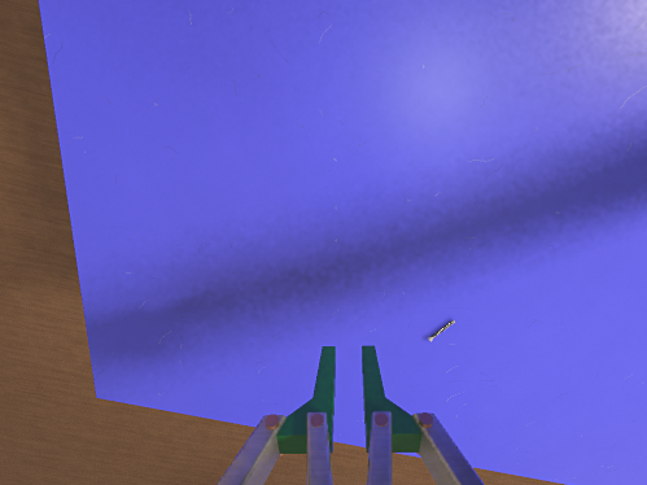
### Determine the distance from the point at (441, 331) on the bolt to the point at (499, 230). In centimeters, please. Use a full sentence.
The Euclidean distance from the point at (441, 331) on the bolt to the point at (499, 230) measures 9.1 centimeters.

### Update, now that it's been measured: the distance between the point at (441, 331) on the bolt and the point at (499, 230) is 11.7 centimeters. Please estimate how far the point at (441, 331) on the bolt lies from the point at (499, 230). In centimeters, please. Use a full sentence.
Measured in 3D, the distance from the point at (441, 331) on the bolt to the point at (499, 230) is 11.7 centimeters.

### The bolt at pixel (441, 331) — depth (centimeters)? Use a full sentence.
Measured from the camera, the bolt at pixel (441, 331) is 32.2 centimeters away.

